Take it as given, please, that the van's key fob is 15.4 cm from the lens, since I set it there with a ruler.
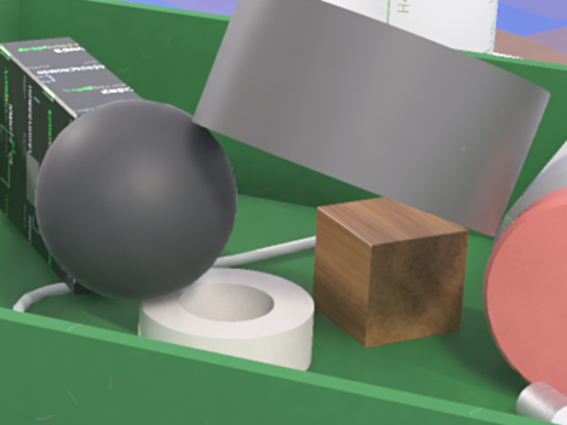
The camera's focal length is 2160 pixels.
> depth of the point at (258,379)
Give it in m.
The camera sees the point at (258,379) at a depth of 0.56 m.
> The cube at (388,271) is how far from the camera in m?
The cube at (388,271) is at a depth of 0.741 m.
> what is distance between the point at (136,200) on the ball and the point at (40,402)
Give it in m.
From the point at (136,200) on the ball to the point at (40,402) it is 0.111 m.
